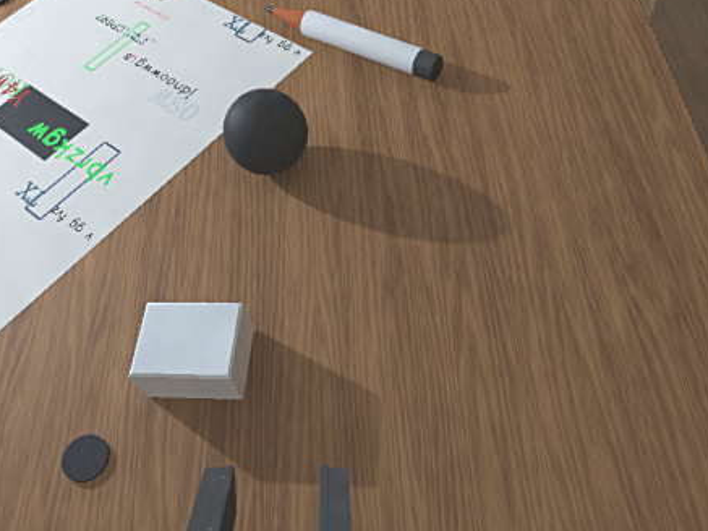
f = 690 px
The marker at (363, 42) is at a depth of 418 mm.
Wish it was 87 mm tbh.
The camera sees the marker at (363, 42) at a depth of 418 mm.
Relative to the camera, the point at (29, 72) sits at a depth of 454 mm.
